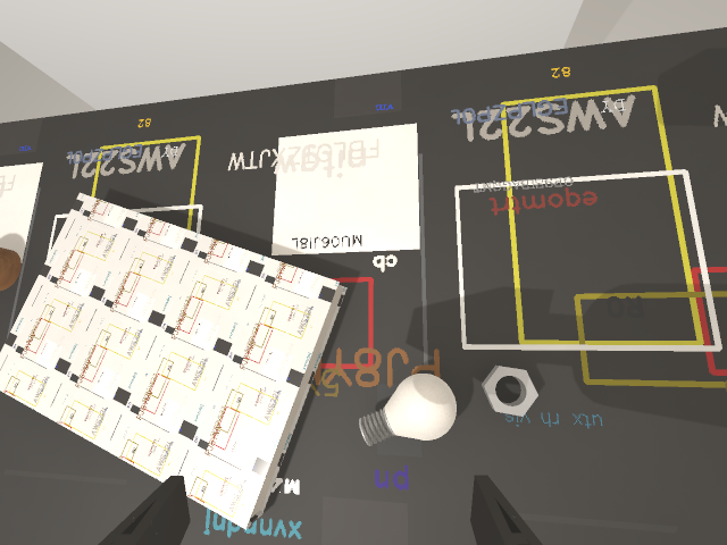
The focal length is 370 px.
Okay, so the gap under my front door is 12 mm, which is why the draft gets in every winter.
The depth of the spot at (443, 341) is 237 mm.
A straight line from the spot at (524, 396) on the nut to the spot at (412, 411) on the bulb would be 68 mm long.
